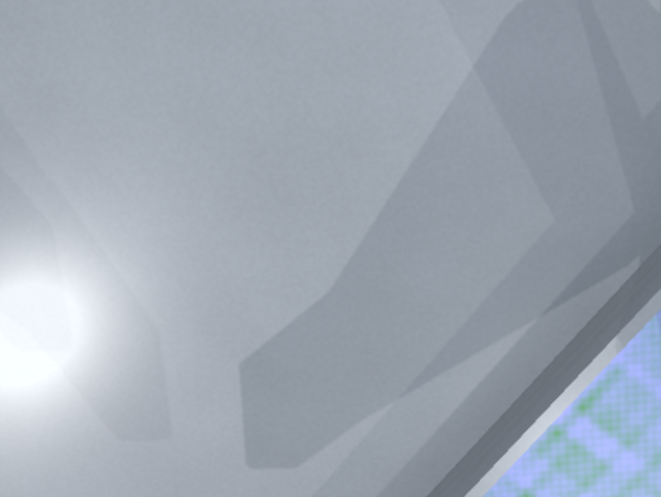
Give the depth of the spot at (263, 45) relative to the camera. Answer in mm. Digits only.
137
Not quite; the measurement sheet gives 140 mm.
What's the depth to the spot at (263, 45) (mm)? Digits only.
140
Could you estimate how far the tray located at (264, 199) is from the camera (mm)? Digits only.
148
